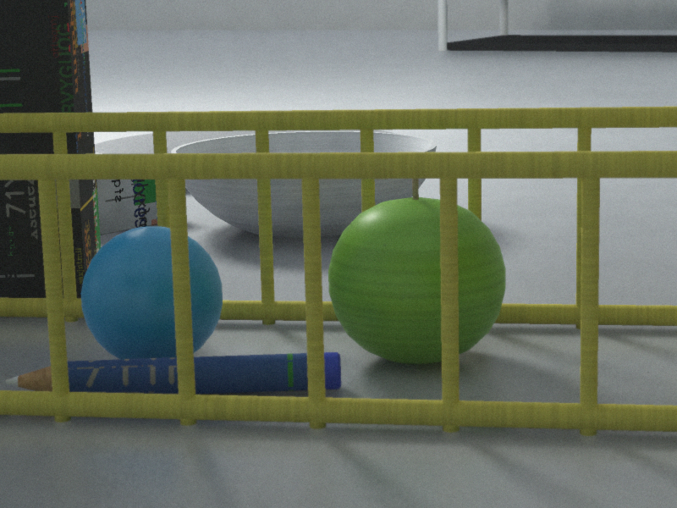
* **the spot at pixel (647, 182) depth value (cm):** 100.2
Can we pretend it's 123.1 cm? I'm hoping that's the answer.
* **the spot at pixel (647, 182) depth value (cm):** 100.2
